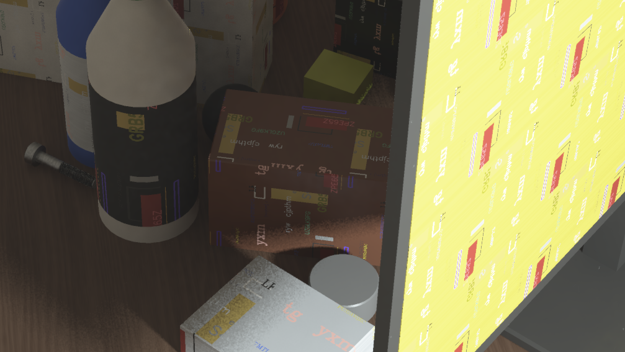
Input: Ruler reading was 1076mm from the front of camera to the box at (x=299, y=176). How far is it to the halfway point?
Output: 538mm
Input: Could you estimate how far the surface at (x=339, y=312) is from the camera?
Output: 1059mm
